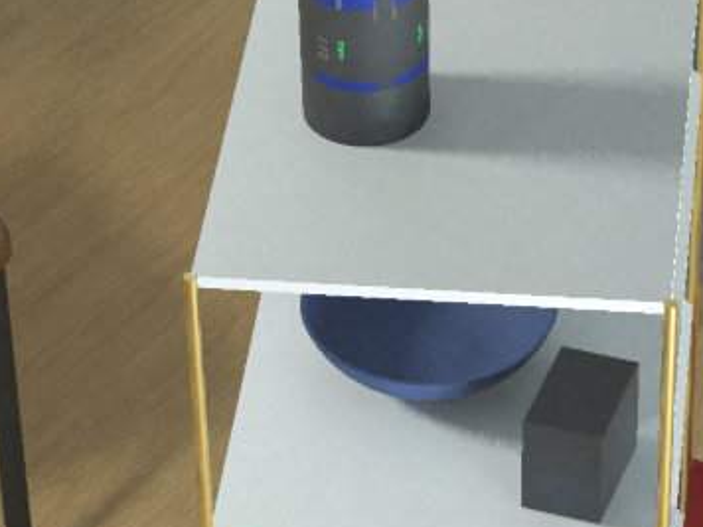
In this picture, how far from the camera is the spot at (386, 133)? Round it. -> 7 ft
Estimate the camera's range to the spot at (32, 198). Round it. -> 15 ft
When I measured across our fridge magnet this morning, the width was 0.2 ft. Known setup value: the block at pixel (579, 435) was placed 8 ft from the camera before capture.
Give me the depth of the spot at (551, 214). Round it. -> 8 ft
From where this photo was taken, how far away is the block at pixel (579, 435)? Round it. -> 8 ft
